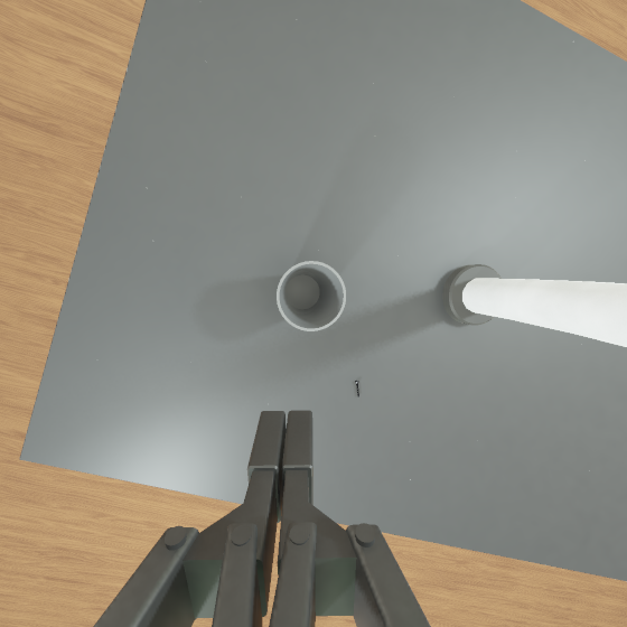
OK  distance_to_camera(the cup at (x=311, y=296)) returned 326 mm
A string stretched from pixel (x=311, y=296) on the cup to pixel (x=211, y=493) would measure 243 mm.
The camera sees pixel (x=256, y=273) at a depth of 318 mm.
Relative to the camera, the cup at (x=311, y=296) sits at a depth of 326 mm.
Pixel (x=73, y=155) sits 806 mm from the camera.
